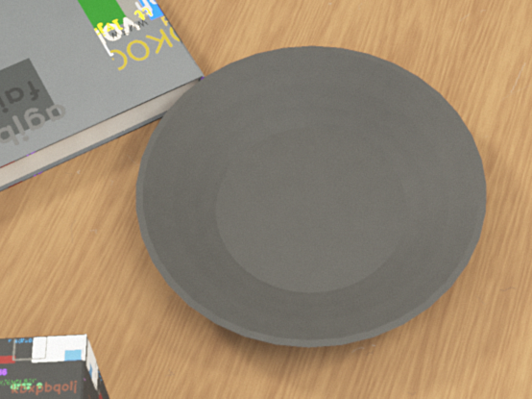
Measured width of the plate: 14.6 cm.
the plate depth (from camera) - 55.4 cm
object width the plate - 14.6 cm
